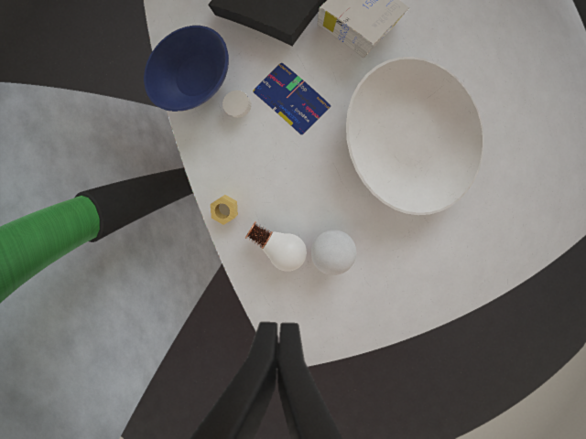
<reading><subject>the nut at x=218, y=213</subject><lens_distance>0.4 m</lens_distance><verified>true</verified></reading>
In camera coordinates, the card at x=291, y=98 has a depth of 0.35 m.
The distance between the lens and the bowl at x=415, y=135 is 0.36 m.
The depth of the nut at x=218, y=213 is 0.4 m.
